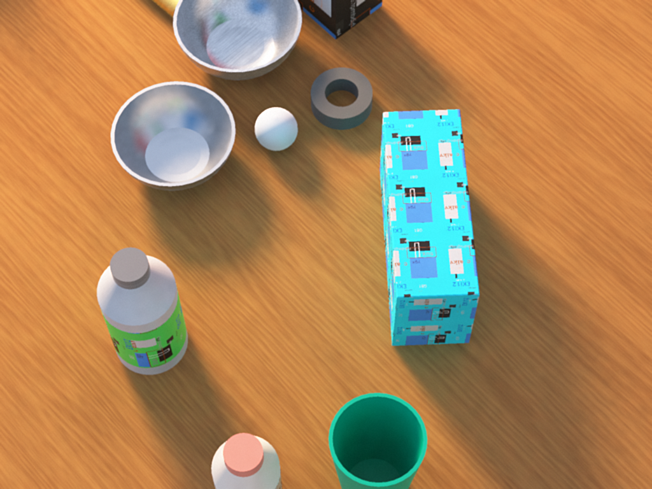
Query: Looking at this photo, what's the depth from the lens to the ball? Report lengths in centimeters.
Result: 121.5 cm
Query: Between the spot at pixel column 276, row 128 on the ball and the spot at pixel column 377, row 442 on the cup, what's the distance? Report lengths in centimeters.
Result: 31.3 cm
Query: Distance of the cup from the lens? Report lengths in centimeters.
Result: 107.5 cm
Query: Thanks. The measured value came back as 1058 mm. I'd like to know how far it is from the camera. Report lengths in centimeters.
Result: 105.8 cm
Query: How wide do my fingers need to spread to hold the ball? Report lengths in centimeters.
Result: 3.8 cm
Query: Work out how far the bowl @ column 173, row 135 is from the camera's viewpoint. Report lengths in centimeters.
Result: 123.2 cm
